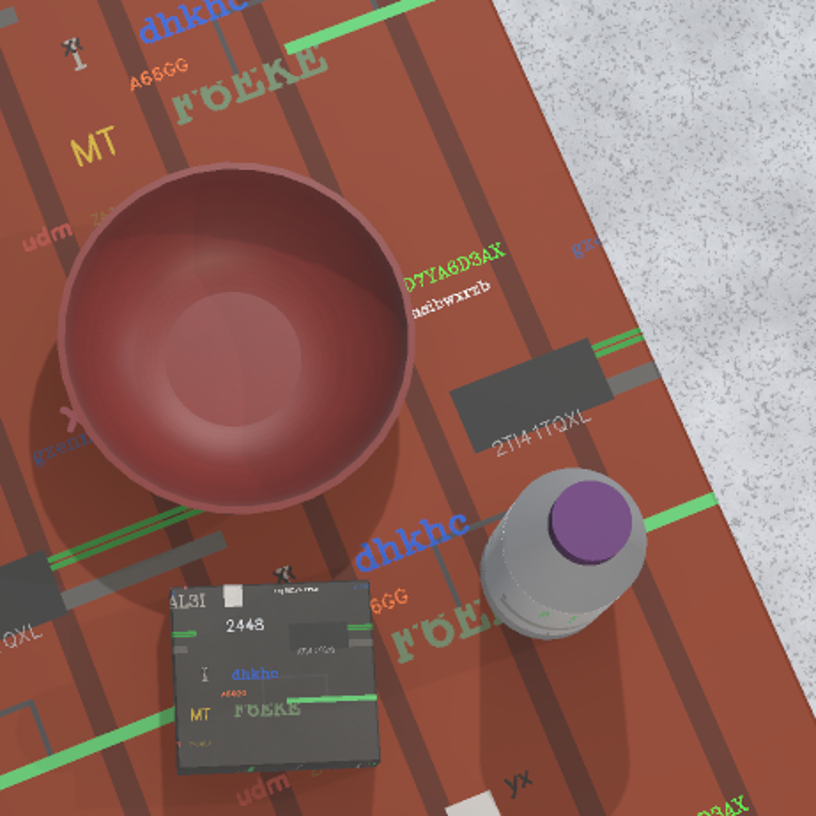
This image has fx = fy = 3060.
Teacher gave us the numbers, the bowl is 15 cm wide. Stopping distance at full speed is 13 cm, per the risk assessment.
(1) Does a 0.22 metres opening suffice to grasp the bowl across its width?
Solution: yes
